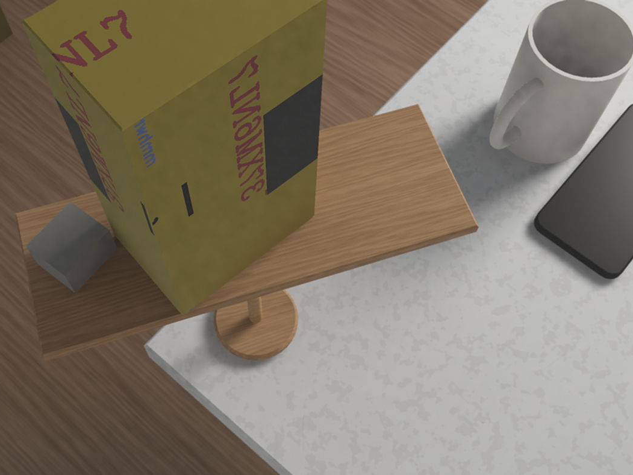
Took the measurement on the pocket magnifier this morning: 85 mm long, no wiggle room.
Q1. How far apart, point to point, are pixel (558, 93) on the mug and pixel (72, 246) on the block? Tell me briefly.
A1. About 366 mm, straight-line.

